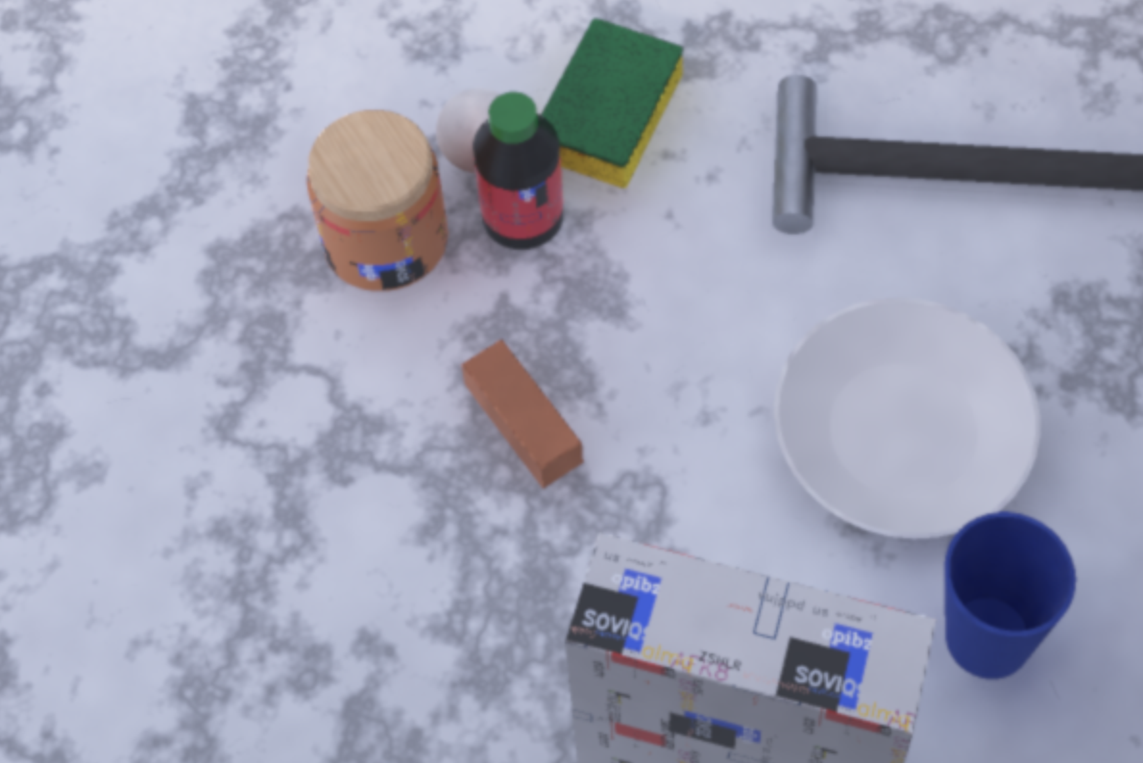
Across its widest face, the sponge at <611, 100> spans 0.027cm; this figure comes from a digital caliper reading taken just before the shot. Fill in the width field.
I think there's been a mix-up: it looks like 7.3cm, not 0.027cm.
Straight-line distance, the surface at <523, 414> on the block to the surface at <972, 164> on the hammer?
34.3cm
